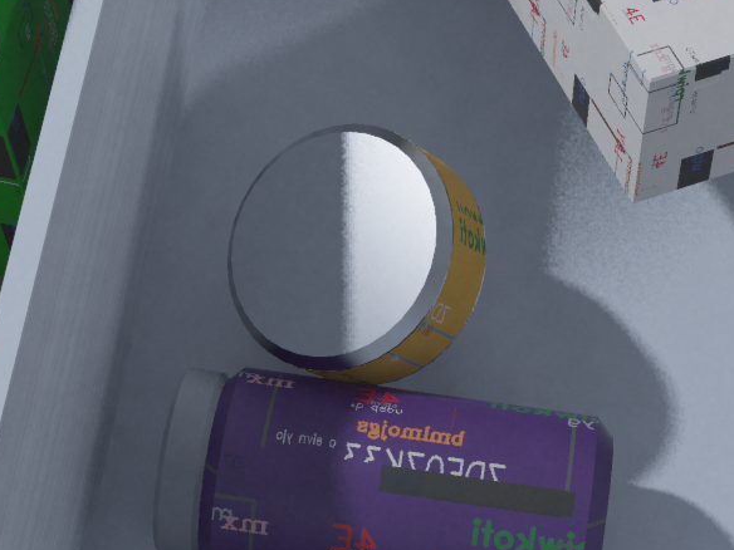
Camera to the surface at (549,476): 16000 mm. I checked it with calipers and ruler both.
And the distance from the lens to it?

Roughly 704 mm. The 16000 mm figure must have the wrong number or unit.

